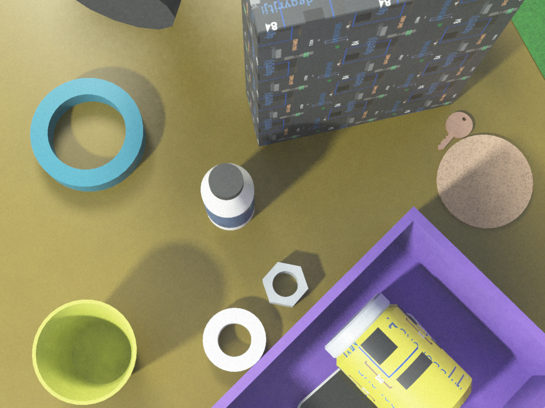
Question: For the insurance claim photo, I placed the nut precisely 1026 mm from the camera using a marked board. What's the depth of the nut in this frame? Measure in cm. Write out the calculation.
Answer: Depth = 102.6 cm (from the question)
There's nothing to calculate: the depth is 102.6 cm.
